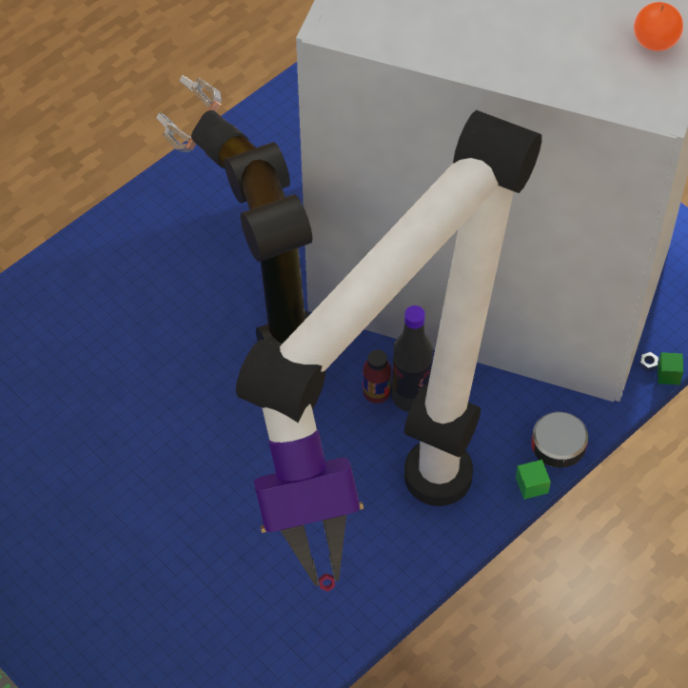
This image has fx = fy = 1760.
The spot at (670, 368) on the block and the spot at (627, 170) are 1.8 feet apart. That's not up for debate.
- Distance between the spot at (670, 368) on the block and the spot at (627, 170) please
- It's 1.8 feet.
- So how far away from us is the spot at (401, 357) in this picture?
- That's 8.9 feet.
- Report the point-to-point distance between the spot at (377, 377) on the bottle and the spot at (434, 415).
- I get 0.7 feet.
